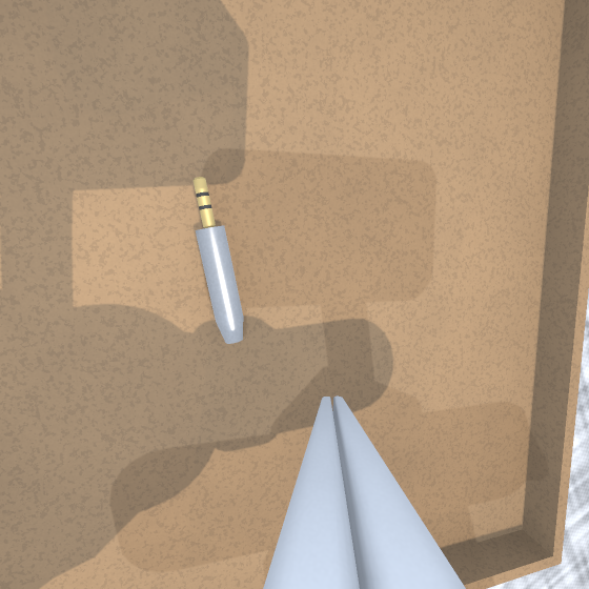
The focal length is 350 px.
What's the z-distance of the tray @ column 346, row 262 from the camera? 0.117 m
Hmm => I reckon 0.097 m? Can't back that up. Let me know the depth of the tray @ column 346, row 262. 0.117 m
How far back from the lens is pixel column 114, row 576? 0.111 m
